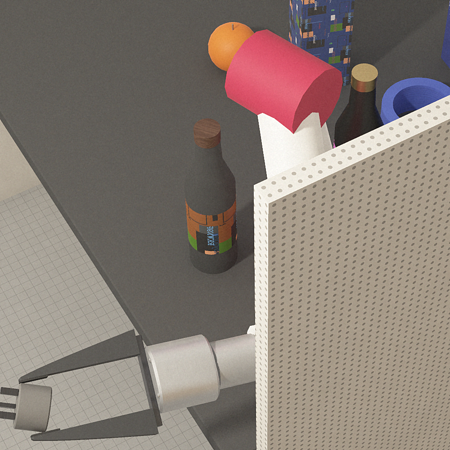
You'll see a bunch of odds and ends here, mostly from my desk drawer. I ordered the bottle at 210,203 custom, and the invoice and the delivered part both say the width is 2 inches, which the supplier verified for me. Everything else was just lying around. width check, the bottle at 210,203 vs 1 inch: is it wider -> Yes.
